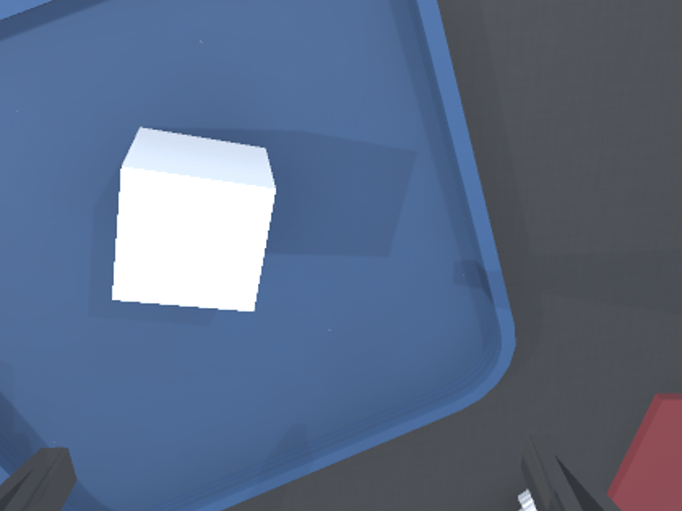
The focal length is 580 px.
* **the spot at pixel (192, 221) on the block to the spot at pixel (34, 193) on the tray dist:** 6.4 cm
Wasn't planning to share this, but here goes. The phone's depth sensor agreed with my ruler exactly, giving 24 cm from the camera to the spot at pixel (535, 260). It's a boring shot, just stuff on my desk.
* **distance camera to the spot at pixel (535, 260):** 24 cm
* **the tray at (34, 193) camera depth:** 18.8 cm
